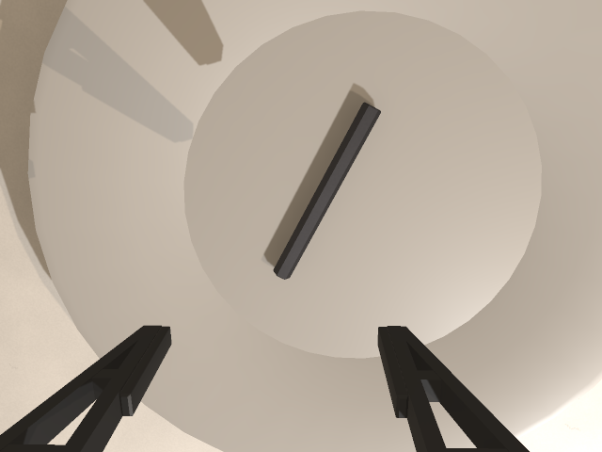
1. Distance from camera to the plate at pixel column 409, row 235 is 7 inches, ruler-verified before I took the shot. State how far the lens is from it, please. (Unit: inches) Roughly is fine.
7
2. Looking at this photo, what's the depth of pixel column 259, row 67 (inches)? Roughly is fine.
6
